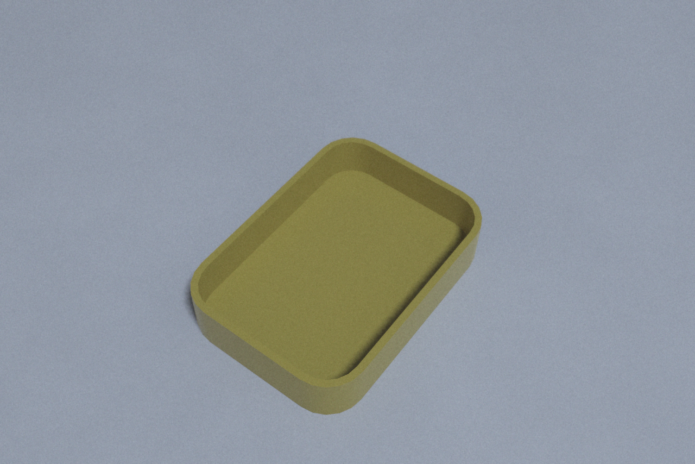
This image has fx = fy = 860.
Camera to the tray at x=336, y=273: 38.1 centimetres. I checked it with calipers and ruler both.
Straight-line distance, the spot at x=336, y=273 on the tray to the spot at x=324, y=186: 5.1 centimetres.
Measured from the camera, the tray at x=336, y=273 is 38.1 centimetres away.
